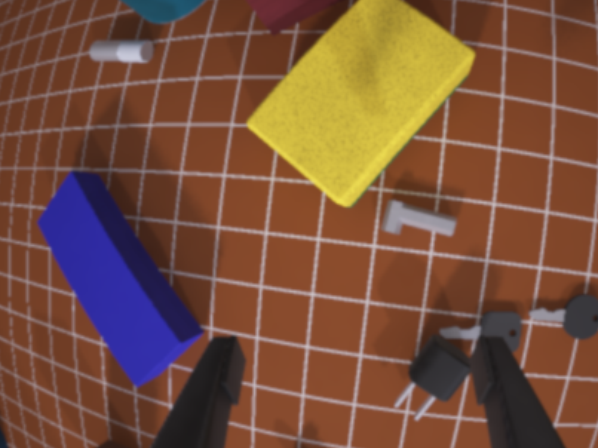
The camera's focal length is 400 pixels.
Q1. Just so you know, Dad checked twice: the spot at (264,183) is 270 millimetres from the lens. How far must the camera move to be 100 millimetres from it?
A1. That would be 170 millimetres.

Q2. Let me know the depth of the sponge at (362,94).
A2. Depth: 216 millimetres.

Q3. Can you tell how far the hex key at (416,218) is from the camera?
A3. The depth is 233 millimetres.

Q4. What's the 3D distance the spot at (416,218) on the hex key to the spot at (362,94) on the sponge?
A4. Straight line: 80 millimetres.

